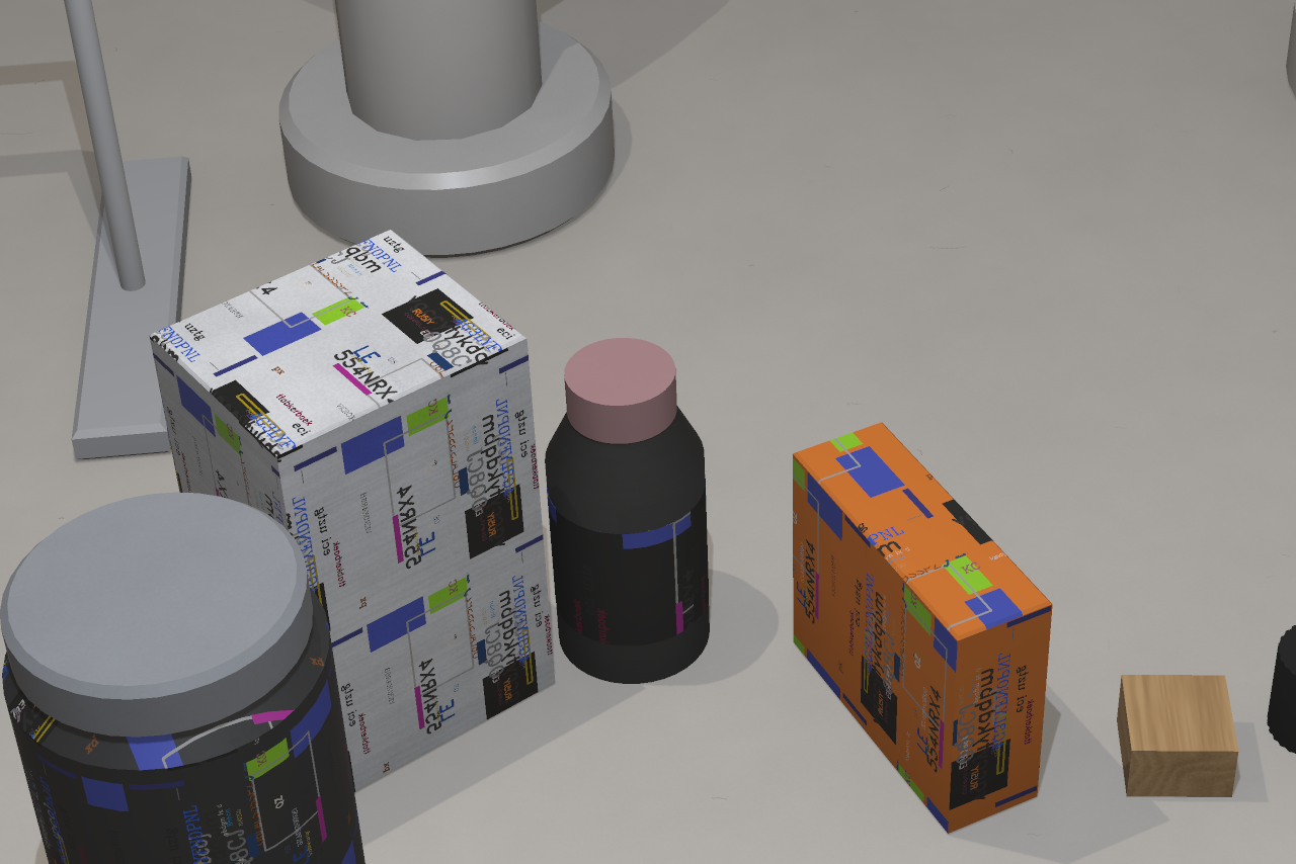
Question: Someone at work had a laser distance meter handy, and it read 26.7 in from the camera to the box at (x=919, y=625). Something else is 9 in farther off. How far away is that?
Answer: Going by the figure you gave, it's 35.7 in.

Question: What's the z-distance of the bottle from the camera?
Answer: That's 28.1 in.

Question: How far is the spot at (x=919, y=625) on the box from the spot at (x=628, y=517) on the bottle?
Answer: I get 3.4 in.

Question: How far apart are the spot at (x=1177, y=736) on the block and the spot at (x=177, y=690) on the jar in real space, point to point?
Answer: Straight line: 11.3 in.

